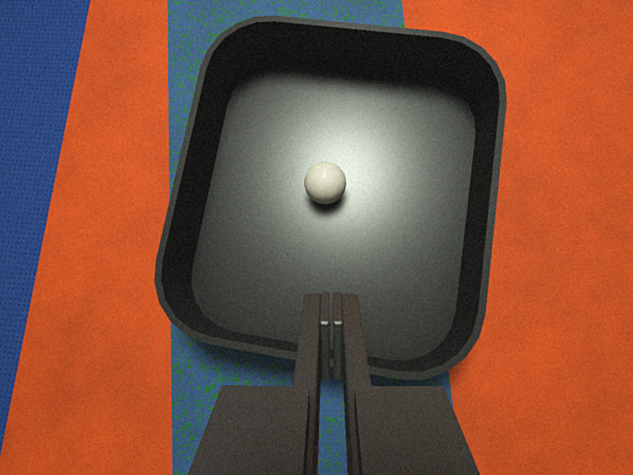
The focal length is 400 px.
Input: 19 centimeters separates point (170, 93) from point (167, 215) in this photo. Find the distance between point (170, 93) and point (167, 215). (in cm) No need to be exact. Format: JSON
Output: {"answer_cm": 19}
